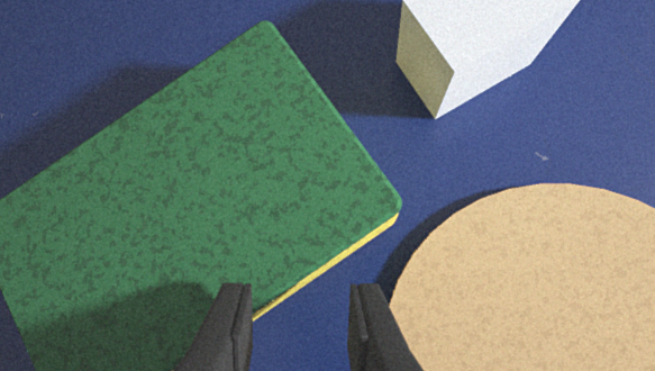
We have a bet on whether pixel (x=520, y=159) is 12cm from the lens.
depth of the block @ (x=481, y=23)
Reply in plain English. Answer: The block @ (x=481, y=23) sits 10cm from the camera.
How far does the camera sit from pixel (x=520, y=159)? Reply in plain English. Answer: Measured from the camera, pixel (x=520, y=159) is 12.7cm away.
